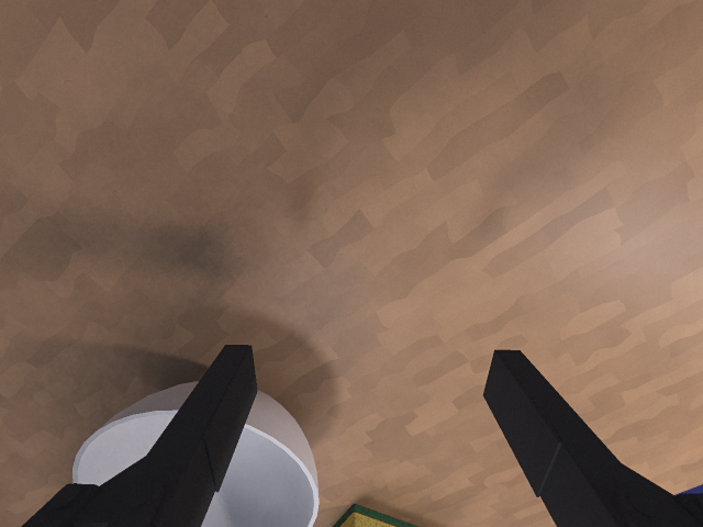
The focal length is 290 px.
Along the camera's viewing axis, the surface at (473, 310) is 8.1 inches out.
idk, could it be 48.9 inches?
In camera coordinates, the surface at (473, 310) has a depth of 8.1 inches.
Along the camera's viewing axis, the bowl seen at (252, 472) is 9.8 inches out.
